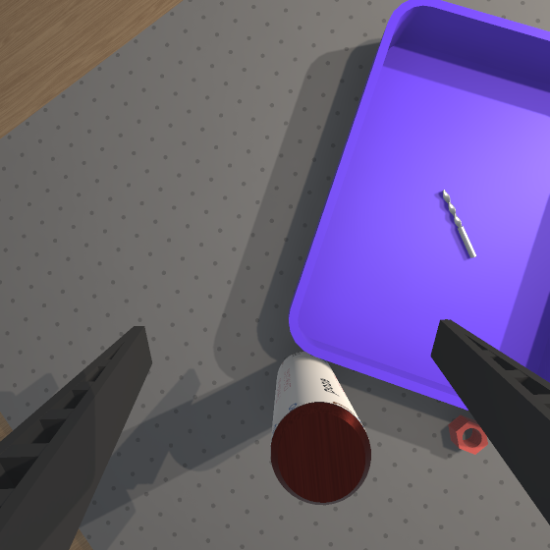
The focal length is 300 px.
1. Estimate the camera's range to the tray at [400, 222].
About 28.8 cm.
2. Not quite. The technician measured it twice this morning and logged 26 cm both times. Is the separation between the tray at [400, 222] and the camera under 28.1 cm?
Yes
